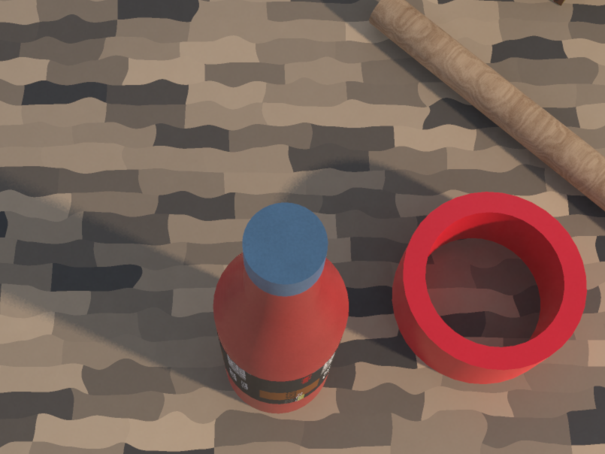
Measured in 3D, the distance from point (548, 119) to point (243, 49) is 19.7 cm.
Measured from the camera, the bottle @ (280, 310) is 36.5 cm away.
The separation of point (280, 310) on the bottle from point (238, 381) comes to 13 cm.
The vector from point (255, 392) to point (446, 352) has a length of 10.6 cm.
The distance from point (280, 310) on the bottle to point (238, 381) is 13 cm.
